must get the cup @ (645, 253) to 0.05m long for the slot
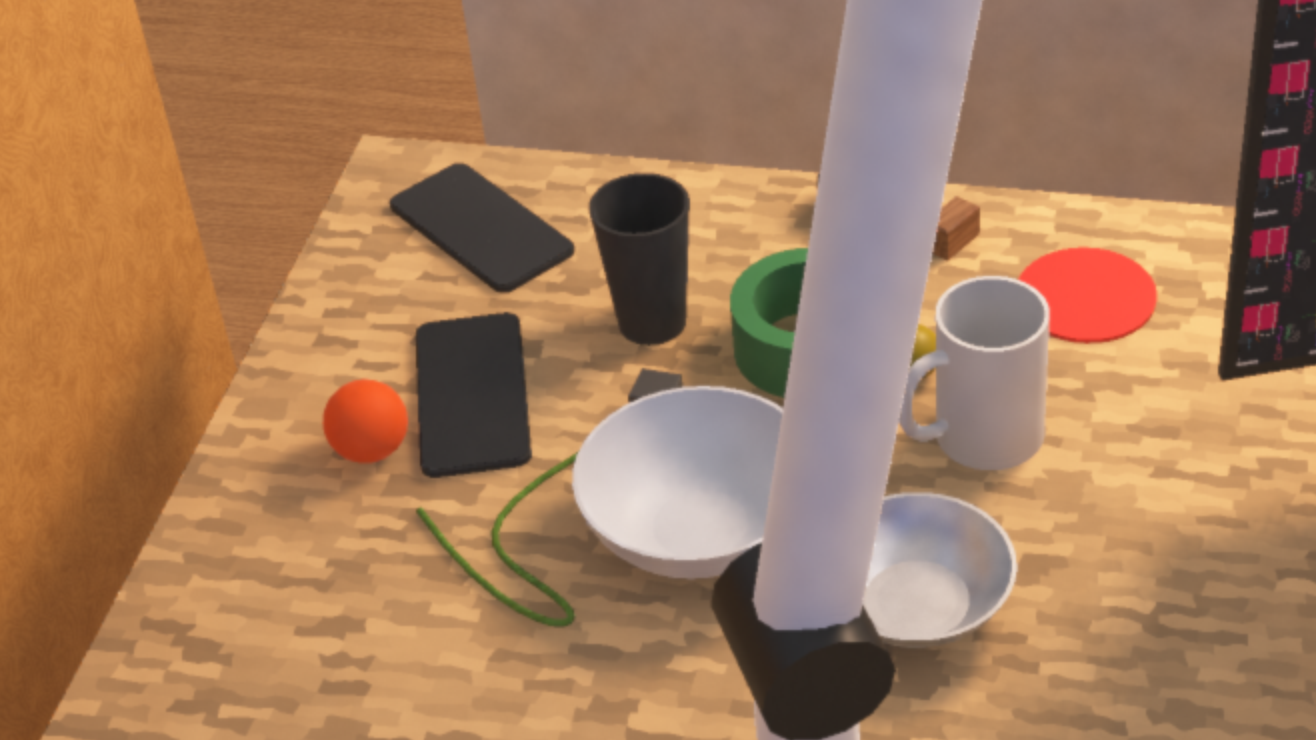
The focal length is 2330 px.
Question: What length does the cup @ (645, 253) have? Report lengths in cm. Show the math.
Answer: Distance ≈ 164.9 cm
Edges: (639, 175), (639, 343)
Apparent size = 343 - 175 = 168 px
Real size = distance · apparent size / focal length = 164.9 · 168 / 2330 = 11.9 cm
